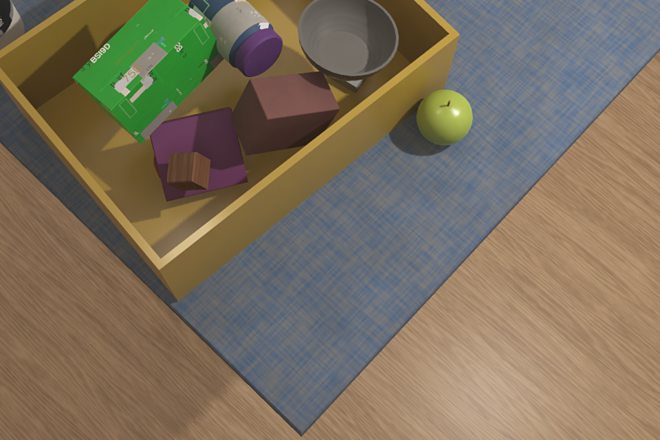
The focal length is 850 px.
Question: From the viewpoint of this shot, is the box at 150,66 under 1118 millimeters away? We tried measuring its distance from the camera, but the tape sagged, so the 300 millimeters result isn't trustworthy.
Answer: Yes.

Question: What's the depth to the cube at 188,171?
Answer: Around 885 millimeters.

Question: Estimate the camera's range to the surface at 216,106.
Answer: Around 1004 millimeters.

